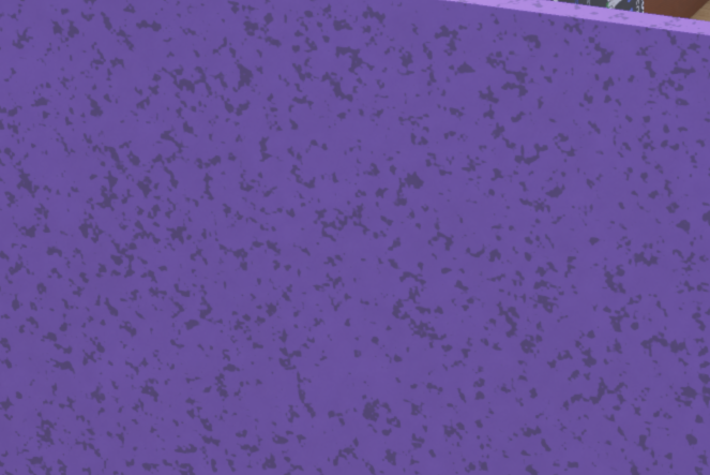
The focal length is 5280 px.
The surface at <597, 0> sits 4.2m from the camera.
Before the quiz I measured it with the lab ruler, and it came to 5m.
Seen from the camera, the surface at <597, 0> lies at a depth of 5m.
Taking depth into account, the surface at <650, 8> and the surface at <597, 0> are 2.7m apart.
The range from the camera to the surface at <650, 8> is 7.7m.
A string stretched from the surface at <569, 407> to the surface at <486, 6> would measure 0.3m.
